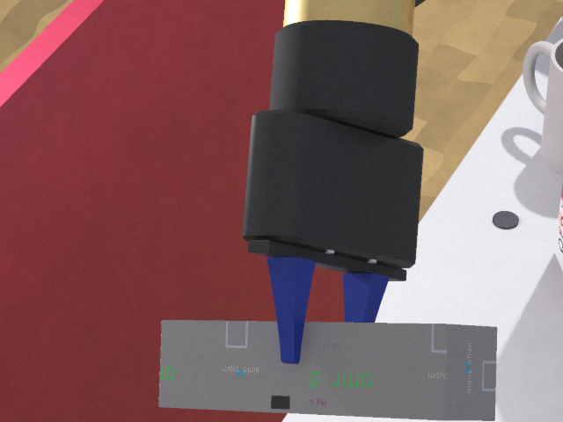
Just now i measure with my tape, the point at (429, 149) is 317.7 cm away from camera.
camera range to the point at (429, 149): 317.7 cm
